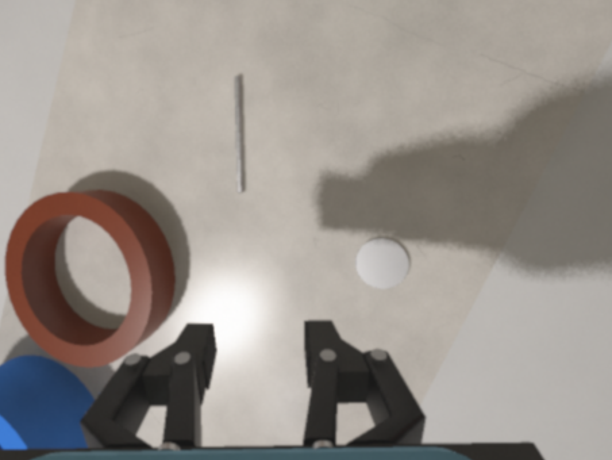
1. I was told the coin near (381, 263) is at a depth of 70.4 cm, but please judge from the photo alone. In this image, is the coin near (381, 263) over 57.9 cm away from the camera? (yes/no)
No.
